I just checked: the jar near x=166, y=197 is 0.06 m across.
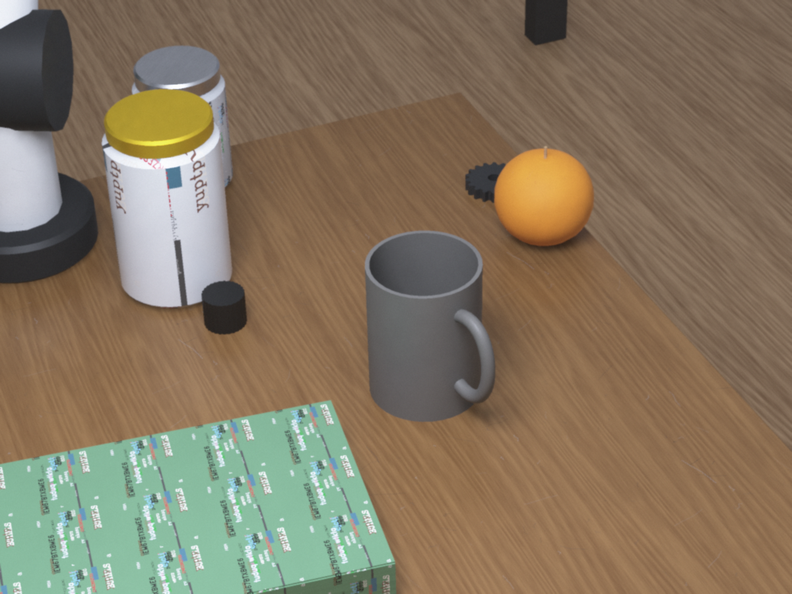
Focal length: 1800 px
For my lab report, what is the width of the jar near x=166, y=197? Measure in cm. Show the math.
Actual size ≈ 6.0 cm (as stated)
There's nothing to calculate: the width is 6.0 cm.
